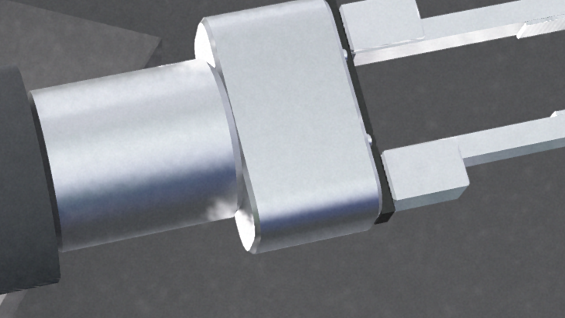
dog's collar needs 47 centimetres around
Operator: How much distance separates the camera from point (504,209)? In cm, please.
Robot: About 245.3 centimetres from the camera.
